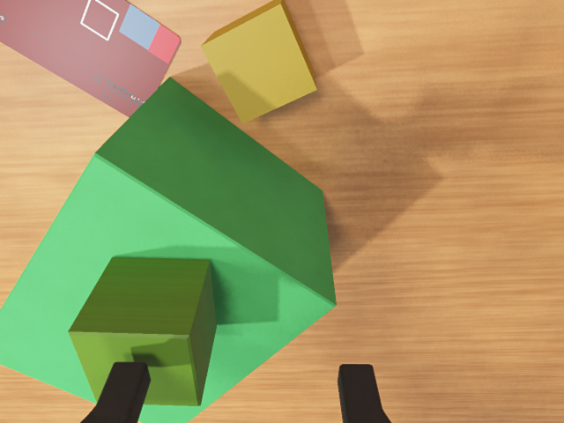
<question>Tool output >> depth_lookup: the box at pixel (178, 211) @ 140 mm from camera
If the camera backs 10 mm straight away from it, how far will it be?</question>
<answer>150 mm</answer>
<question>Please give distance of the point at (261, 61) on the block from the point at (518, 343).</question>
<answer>295 mm</answer>
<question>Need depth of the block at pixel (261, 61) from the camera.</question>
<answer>168 mm</answer>
